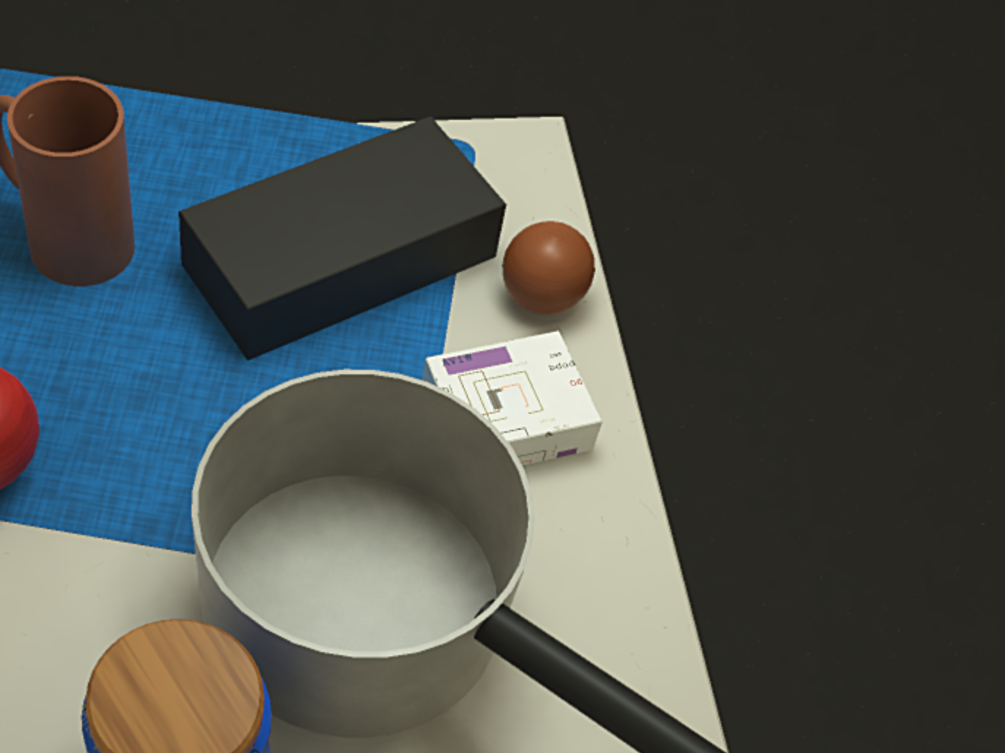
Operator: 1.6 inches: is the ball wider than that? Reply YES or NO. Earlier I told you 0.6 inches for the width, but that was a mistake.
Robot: YES.
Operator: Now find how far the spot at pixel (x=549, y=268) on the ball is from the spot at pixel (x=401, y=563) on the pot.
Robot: Roughly 8.2 inches.
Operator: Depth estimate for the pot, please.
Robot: Roughly 32.7 inches.
